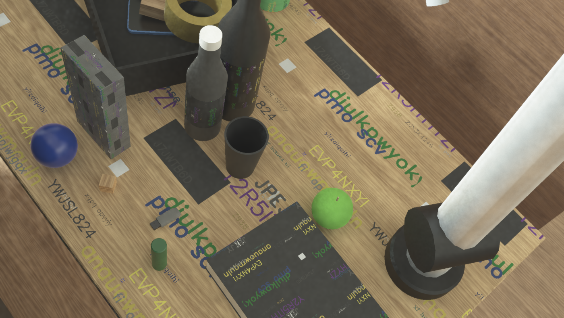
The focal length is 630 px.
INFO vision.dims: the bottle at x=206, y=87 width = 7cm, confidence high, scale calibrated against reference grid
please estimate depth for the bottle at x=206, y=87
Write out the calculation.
Real size ≈ 7.0 cm, as given
Opposite edges: (186, 80), (226, 86)
Size in the image = √((226 - 186)² + (86 - 80)²) = 40 px
Depth = focal length × real size / size in the image = 630 × 7.0 / 40 = 110.2 cm
